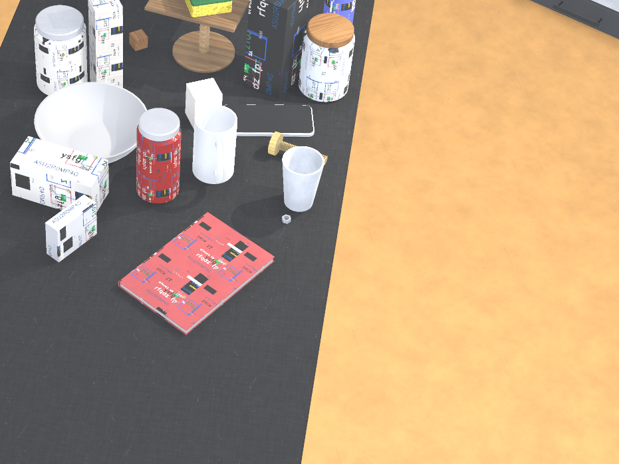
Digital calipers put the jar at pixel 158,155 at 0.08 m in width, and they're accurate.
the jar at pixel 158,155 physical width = 0.08 m
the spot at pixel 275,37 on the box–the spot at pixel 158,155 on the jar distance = 0.4 m
